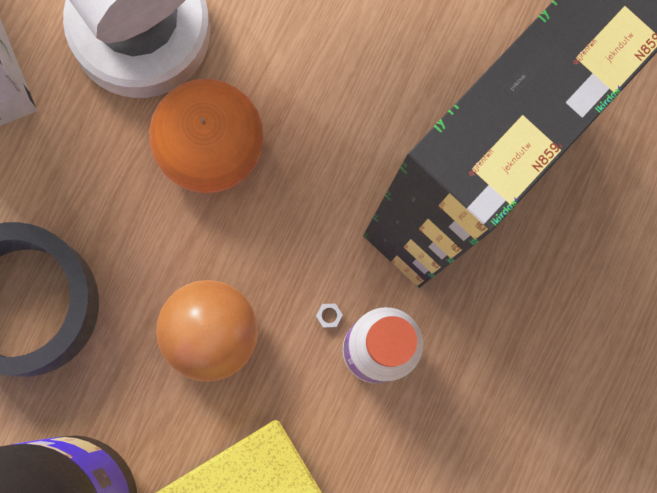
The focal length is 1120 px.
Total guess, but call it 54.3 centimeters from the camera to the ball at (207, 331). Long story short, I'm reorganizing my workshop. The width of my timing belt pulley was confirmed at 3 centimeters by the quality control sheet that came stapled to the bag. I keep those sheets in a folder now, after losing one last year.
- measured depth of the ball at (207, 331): 70.8 centimeters
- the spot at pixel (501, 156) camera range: 53 centimeters
